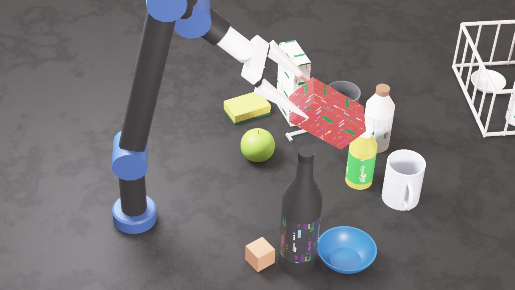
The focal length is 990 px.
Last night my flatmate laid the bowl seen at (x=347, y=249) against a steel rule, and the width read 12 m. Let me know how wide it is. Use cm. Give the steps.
12 m can't be right, so I'll go by the picture.
Distance from the camera: about 199.6 cm
Opposite edges: (317, 250), (376, 250)
Size in pixels = 376 - 317 = 59 px
Real size = distance from the camera * size in pixels / focal length = 199.6 * 59 / 990 = 11.9 cm
